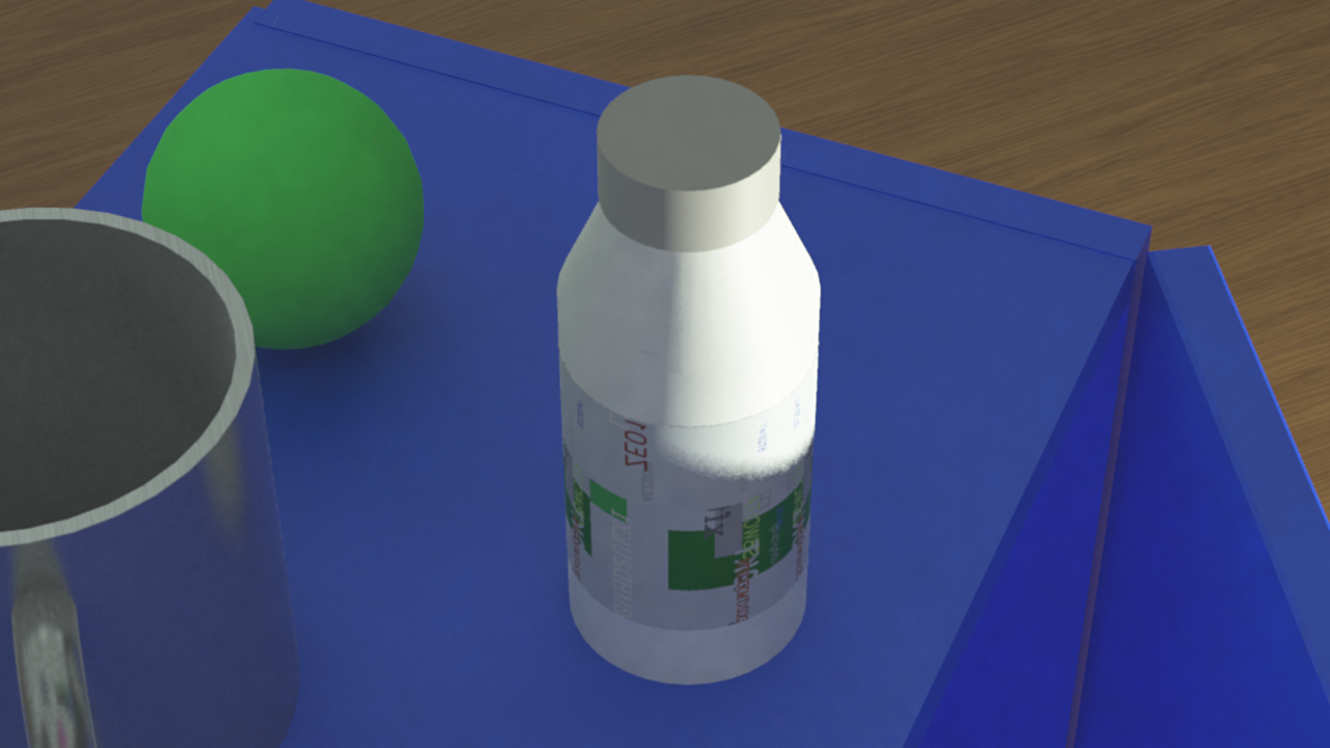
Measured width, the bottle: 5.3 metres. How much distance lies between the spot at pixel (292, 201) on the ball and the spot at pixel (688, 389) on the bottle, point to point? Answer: approx. 0.115 metres
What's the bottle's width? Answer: 5.3 metres can't be right. It looks like about 0.044 metres.
